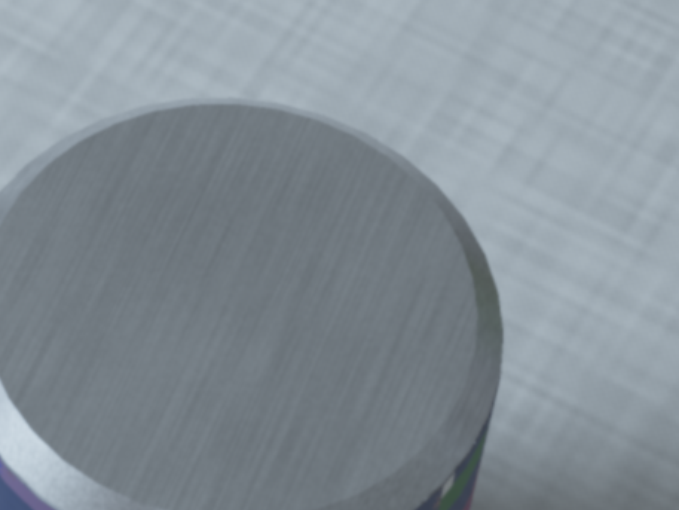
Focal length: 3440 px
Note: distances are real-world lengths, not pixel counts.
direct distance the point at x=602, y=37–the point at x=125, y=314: 195 mm
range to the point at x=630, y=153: 614 mm
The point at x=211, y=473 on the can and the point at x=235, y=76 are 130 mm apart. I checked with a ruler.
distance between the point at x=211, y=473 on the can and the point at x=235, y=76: 130 mm
